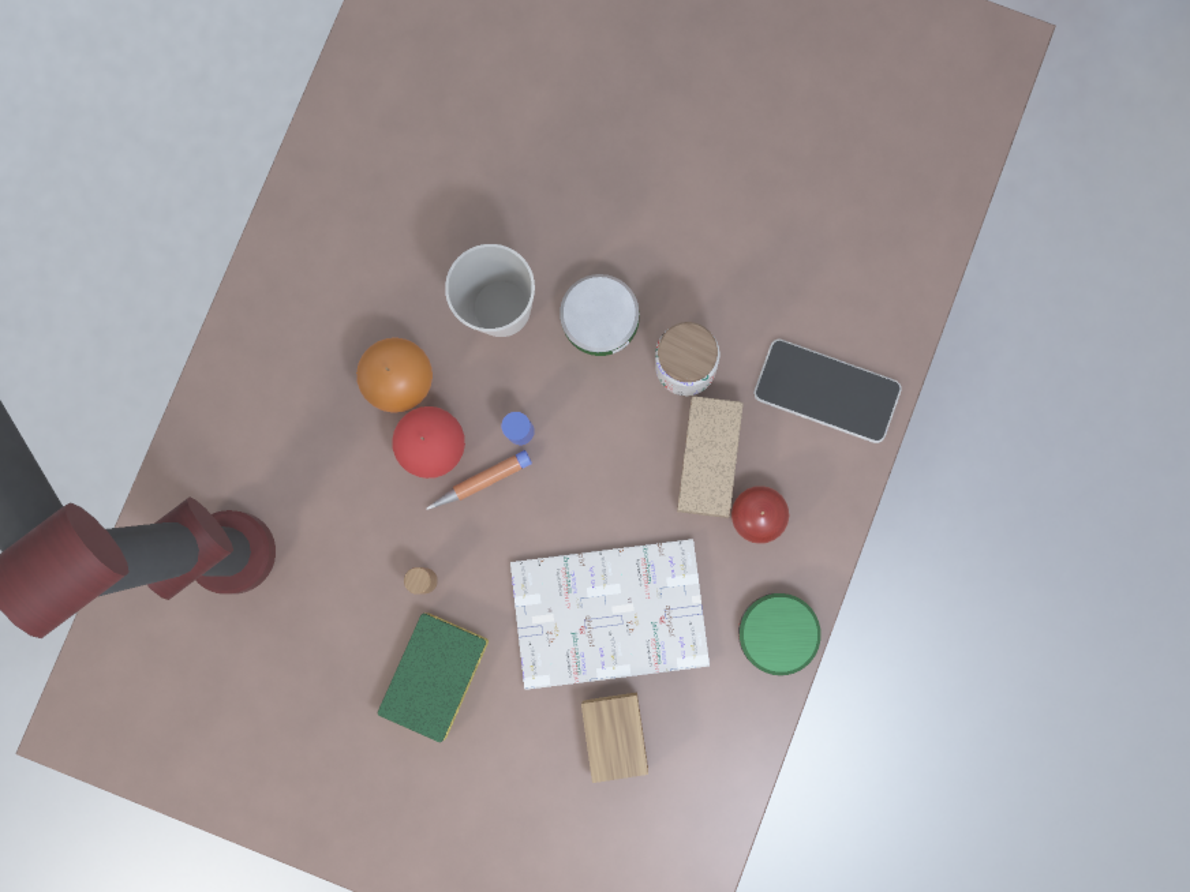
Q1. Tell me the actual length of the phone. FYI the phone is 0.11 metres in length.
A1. 0.11 metres.

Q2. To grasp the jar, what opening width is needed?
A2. 0.05 metres.

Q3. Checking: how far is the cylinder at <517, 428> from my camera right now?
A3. 1.13 metres.

